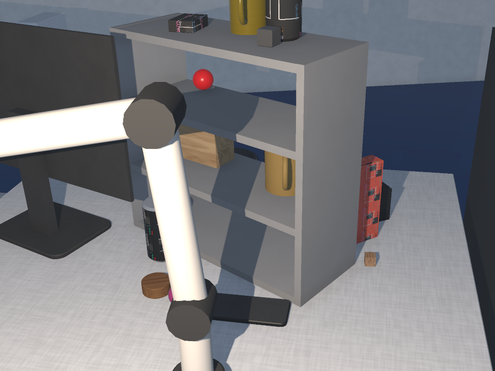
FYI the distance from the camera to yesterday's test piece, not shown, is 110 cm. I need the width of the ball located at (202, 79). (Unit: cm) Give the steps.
Depth ~ 123.0 cm
Edge pixels: (193, 79), (213, 79)
Apparent span = 213 - 193 = 20 px
Focal length ~ 610 px
True span = depth * apparent span / focal length = 123.0 * 20 / 610 = 4.0 cm
